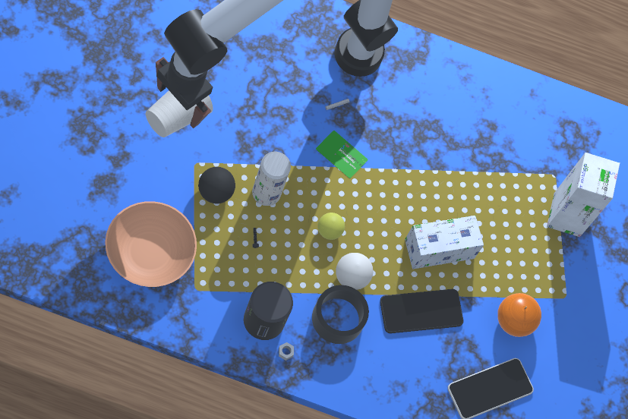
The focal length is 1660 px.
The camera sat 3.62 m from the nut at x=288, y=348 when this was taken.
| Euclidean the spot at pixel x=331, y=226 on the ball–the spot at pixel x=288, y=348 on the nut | 0.29 m |
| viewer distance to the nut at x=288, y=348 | 3.62 m |
